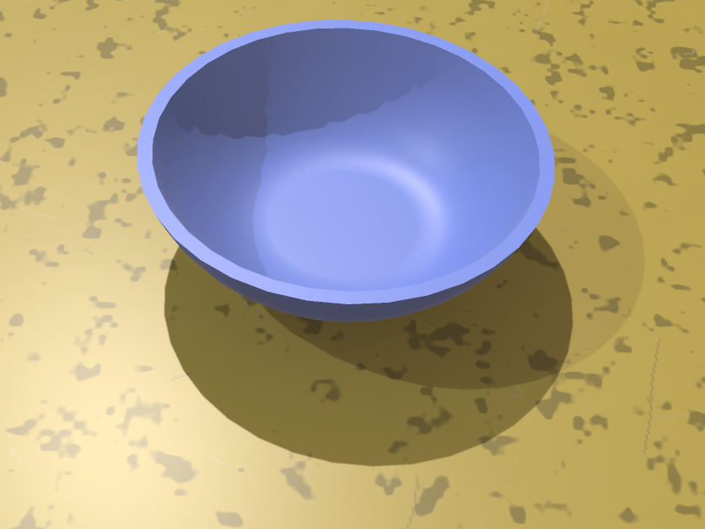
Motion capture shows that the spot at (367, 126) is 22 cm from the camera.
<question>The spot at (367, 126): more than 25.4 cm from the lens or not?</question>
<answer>no</answer>
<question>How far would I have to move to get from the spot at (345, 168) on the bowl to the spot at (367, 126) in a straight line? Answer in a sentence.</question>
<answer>Going straight from the spot at (345, 168) on the bowl to the spot at (367, 126) covers 0.9 cm.</answer>
